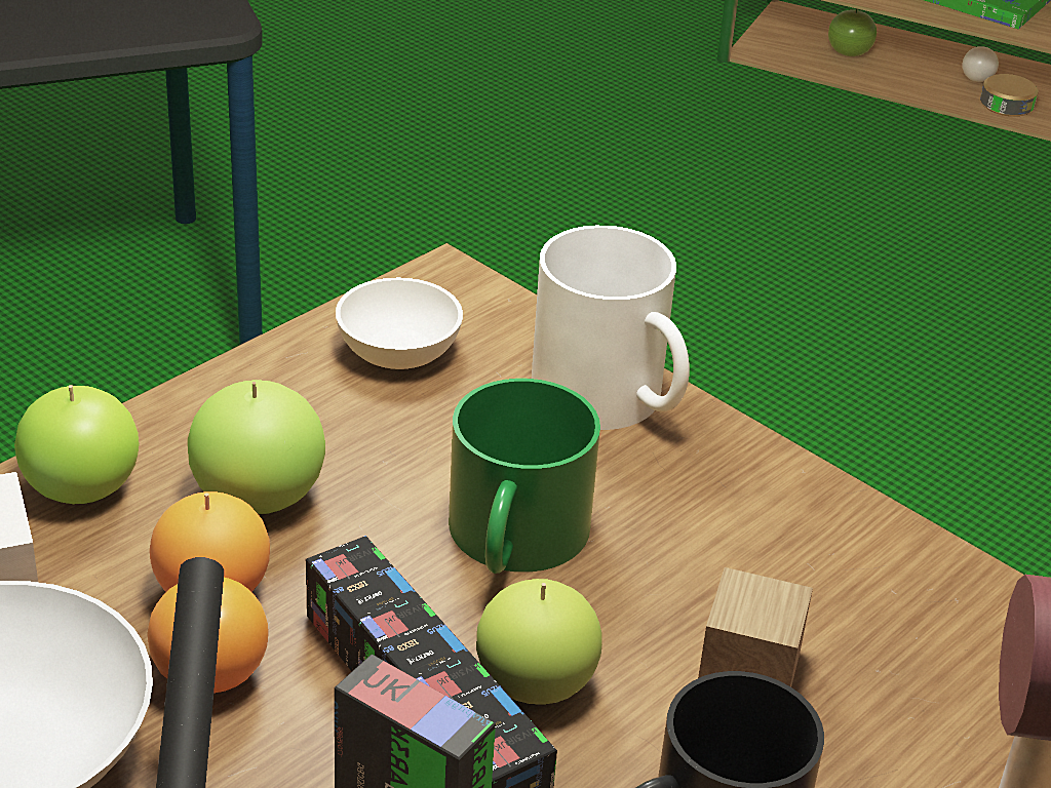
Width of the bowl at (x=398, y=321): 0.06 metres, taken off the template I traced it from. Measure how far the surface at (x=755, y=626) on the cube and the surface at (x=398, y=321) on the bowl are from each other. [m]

0.29 metres

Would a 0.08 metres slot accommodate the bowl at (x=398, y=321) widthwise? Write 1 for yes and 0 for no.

1

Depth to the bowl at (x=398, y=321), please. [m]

0.93 metres

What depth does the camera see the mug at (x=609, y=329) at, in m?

0.85 metres

